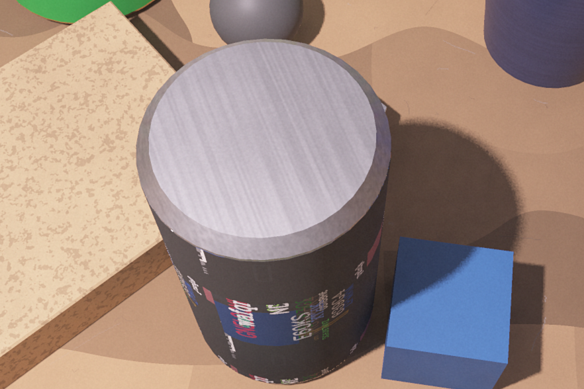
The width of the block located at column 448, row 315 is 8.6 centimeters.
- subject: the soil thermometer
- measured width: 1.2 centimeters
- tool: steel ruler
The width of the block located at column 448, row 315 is 8.6 centimeters.
